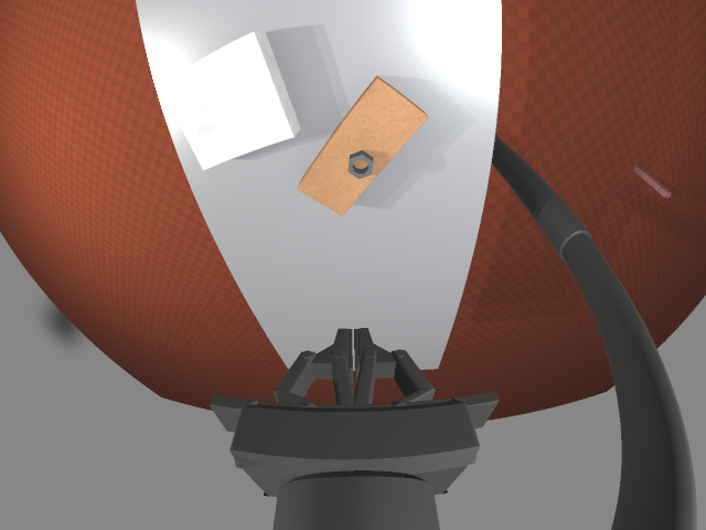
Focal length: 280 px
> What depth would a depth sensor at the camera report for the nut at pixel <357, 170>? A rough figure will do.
0.37 metres.
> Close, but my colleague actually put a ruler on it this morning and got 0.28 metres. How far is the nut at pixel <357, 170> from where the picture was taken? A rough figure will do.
0.28 metres.
